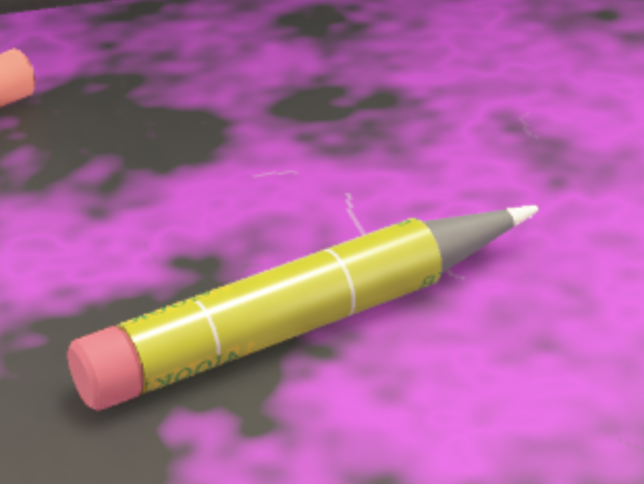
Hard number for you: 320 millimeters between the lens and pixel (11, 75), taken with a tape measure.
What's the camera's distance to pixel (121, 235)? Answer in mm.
About 282 millimetres.

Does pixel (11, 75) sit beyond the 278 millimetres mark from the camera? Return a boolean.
True

